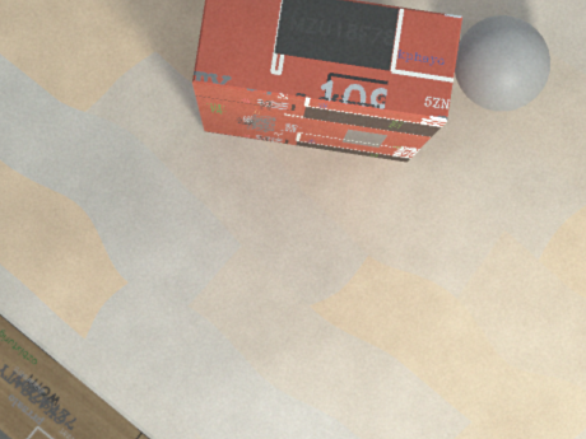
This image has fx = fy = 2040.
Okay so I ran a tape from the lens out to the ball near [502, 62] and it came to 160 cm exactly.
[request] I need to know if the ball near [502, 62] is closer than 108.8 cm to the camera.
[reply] Nope
